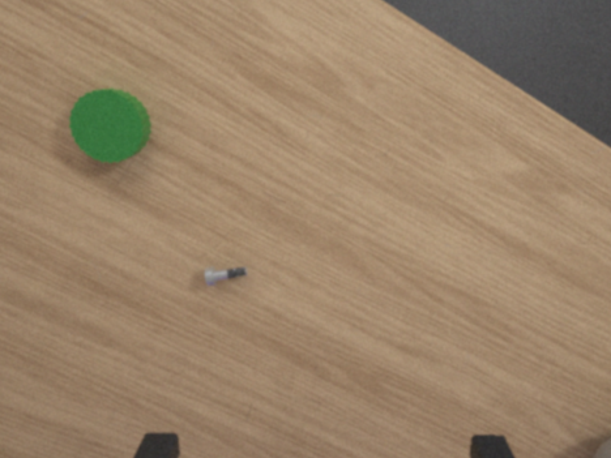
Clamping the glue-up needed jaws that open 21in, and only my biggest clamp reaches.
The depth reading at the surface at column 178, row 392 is 12.7in.
